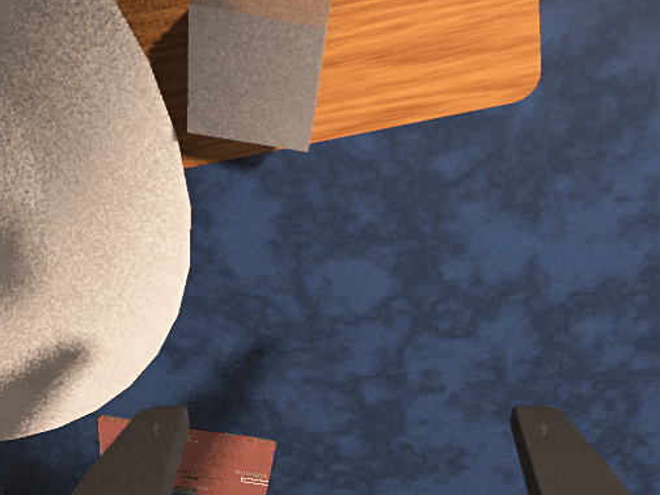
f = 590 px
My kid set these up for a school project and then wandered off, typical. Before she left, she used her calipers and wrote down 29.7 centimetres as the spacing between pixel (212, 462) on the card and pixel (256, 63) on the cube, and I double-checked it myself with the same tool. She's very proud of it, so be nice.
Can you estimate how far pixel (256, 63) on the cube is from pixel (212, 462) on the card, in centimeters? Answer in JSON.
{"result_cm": 29.7}

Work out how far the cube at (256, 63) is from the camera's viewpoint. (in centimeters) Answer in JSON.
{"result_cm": 20.9}

